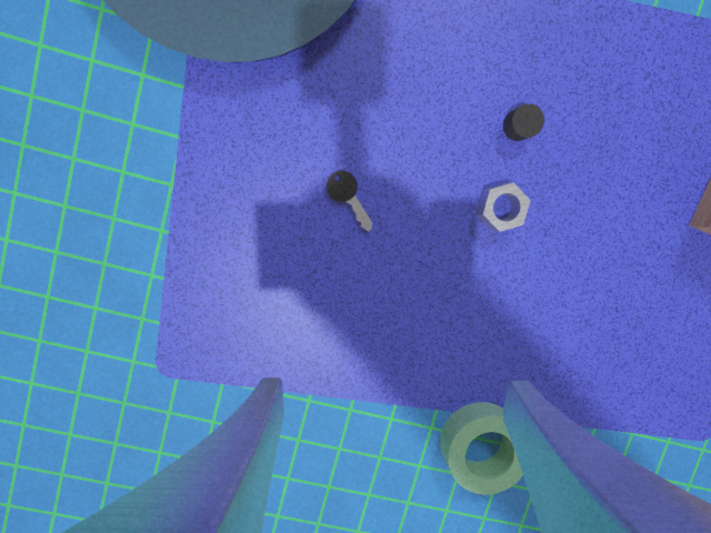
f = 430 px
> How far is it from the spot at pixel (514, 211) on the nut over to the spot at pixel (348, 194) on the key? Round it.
The segment joining the spot at pixel (514, 211) on the nut and the spot at pixel (348, 194) on the key has a length of 10 cm.
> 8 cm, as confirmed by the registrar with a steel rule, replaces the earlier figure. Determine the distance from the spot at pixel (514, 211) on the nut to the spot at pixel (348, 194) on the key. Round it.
The 3D distance between the spot at pixel (514, 211) on the nut and the spot at pixel (348, 194) on the key comes to 8 cm.
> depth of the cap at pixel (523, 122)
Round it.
The z-distance from the camera to the cap at pixel (523, 122) is 19 cm.
